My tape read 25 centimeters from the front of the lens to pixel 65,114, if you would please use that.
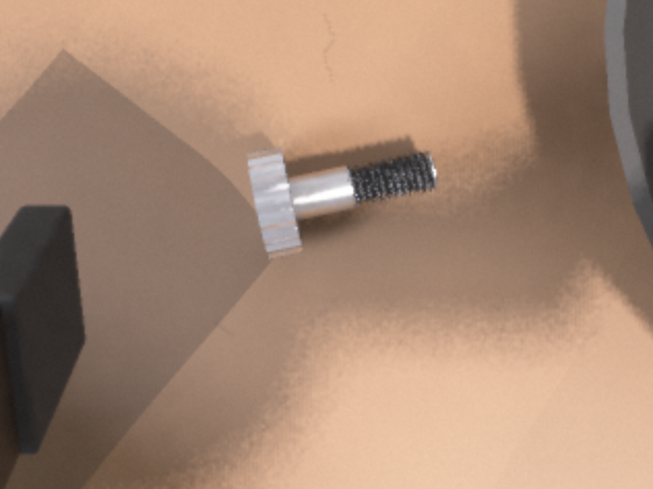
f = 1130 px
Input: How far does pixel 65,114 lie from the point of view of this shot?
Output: 25 centimeters
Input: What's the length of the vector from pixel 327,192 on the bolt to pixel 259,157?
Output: about 1.6 centimeters
